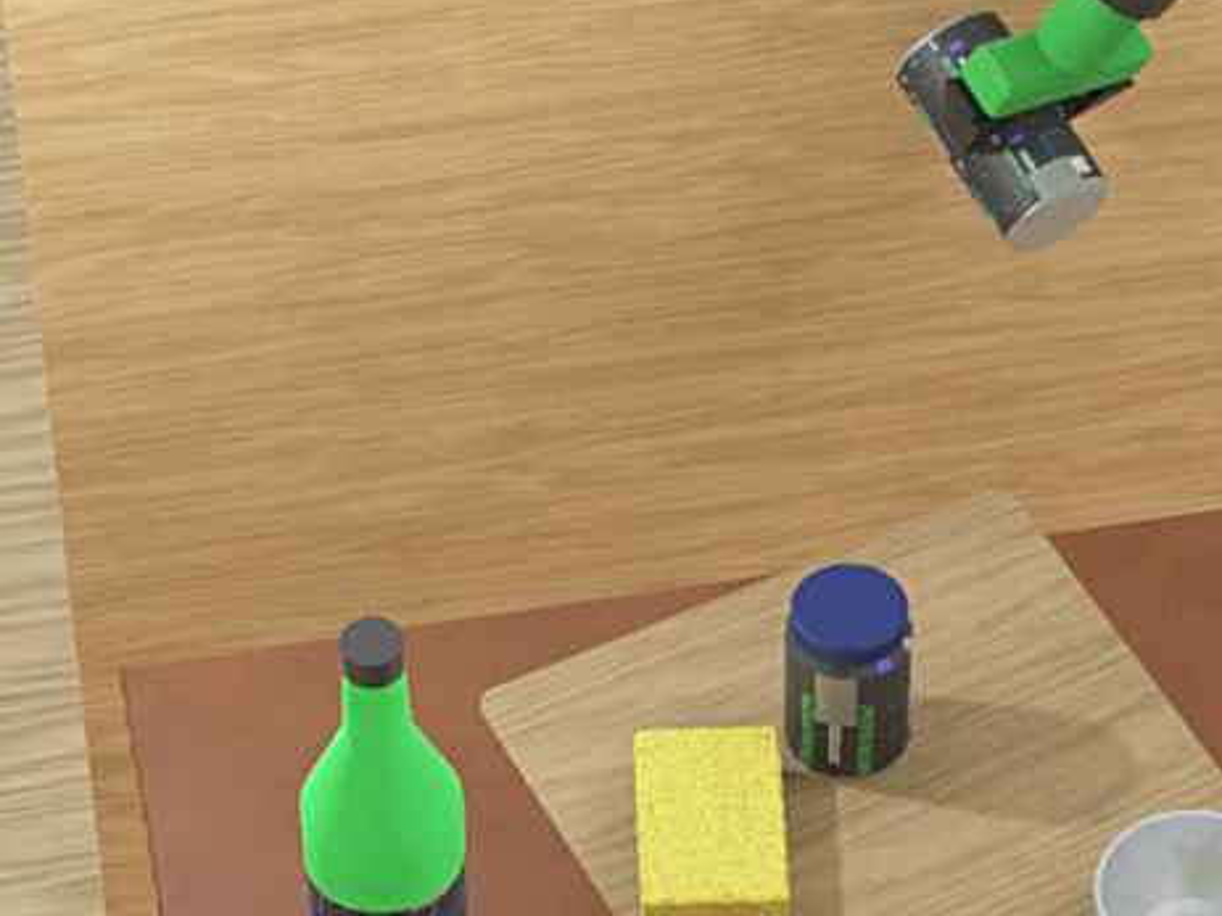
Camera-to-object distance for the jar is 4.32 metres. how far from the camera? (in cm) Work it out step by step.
Depth = 432.0 cm (given)
So the depth is 432.0 cm.
